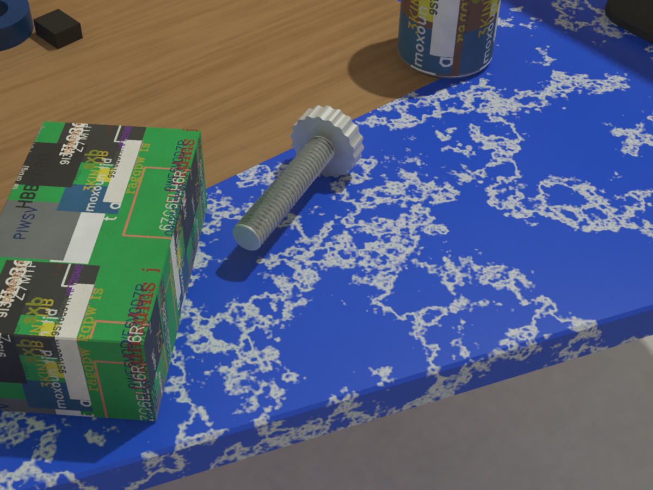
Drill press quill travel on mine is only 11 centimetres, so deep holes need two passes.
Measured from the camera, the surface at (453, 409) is 135 centimetres away.
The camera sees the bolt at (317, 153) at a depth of 65 centimetres.
